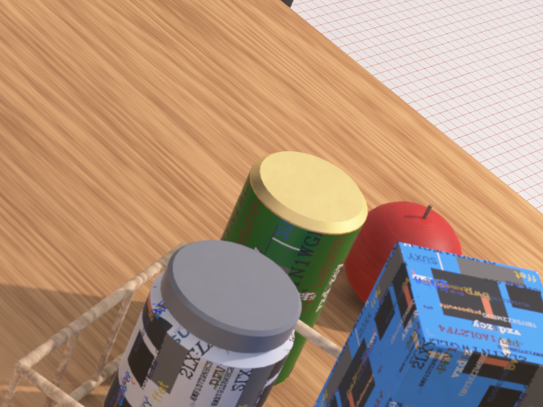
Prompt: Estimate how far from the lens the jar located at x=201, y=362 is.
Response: approx. 89.7cm

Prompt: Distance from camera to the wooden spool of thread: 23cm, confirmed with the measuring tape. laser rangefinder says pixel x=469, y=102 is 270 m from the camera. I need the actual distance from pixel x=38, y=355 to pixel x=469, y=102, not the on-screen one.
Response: approx. 183cm

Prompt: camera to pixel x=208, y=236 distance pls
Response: approx. 113.8cm

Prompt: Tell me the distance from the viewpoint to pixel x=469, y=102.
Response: That 270 m doesn't fit this picture. I'd estimate 266.2cm.

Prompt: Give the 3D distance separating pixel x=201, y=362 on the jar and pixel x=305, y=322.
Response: approx. 13.1cm

